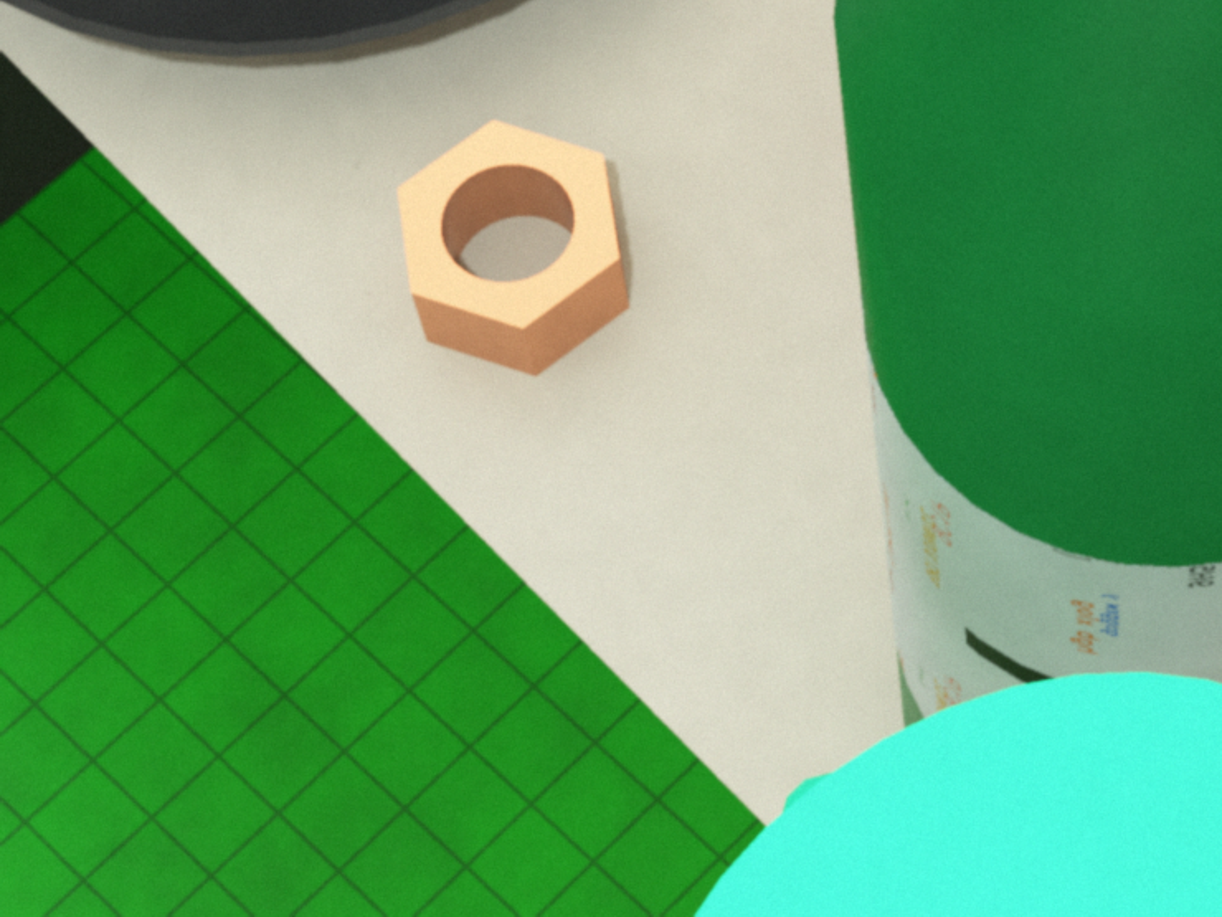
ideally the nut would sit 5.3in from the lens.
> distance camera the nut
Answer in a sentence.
The depth is 29.3in.
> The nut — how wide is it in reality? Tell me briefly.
Looks like 1.5in.
